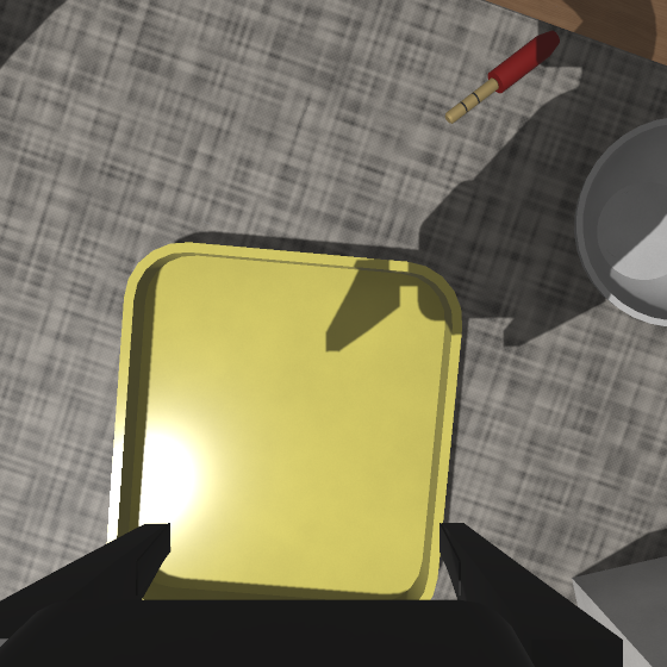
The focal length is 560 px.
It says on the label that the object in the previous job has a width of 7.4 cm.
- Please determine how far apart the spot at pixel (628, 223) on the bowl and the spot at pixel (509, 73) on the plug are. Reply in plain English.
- Approximately 9.7 cm.
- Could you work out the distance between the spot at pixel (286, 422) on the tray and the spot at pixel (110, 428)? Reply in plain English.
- Straight line: 9.2 cm.
